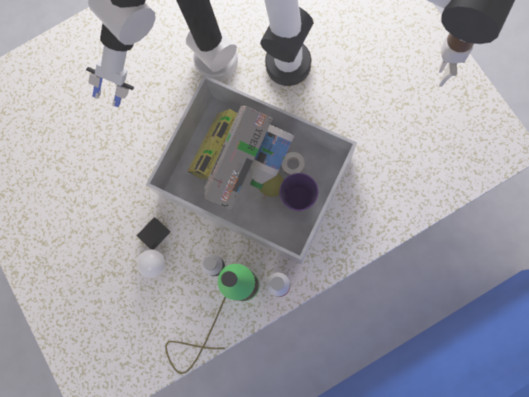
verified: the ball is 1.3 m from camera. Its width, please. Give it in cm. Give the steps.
Distance from the camera ≈ 130.0 cm (your figure)
Edge pixels: (137, 263), (164, 263)
Size in the image = 164 − 137 = 27 px
Focal length ≈ 550 px
True size = distance from the camera × size in the image / focal length = 130.0 × 27 / 550 = 6.4 cm
